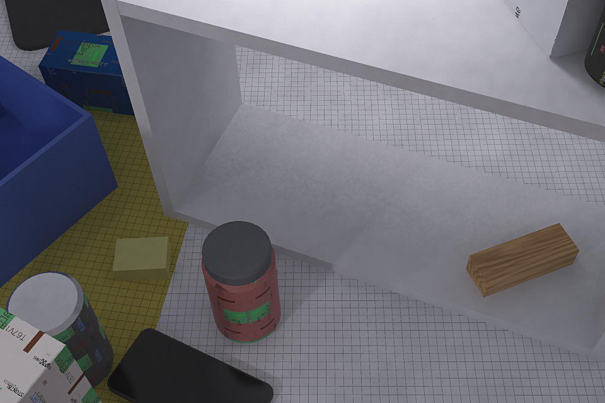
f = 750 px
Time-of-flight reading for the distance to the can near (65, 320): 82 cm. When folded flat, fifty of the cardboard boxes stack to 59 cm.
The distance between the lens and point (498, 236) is 104 cm.
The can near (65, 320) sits 82 cm from the camera.
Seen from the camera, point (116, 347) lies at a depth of 98 cm.
